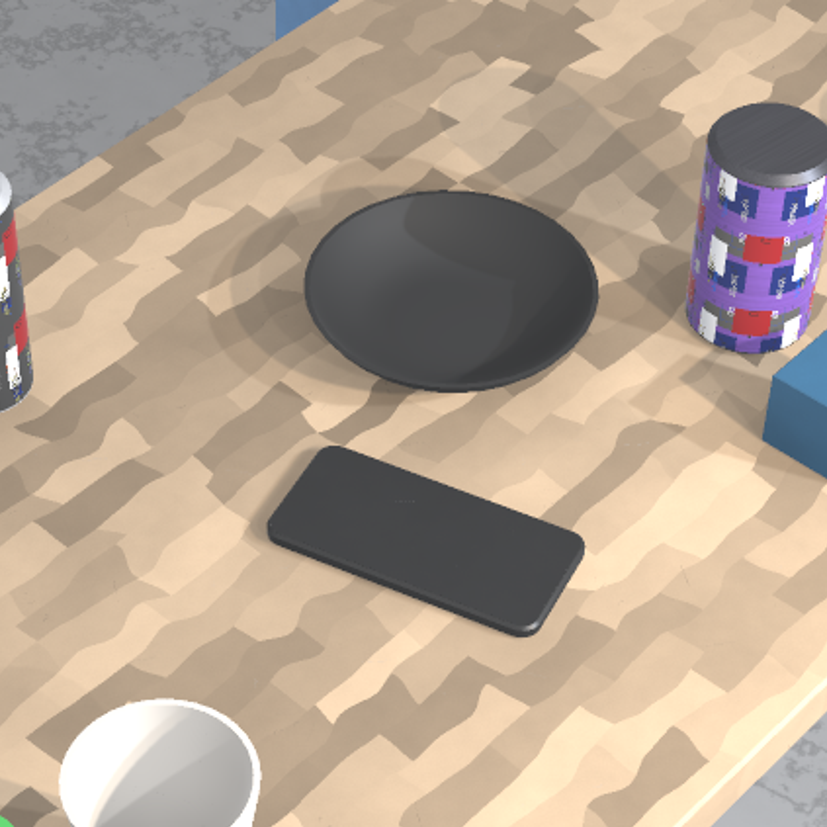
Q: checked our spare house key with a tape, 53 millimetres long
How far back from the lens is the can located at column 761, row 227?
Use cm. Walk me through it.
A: Real size ≈ 13.2 cm
Endpoints: (745, 353), (778, 105)
Apparent size = √((778 - 745)² + (353 - 105)²) = 250 px
Focal length ≈ 2570 px
Distance = focal length · real size / apparent size = 2570 · 13.2 / 250 = 135.7 cm
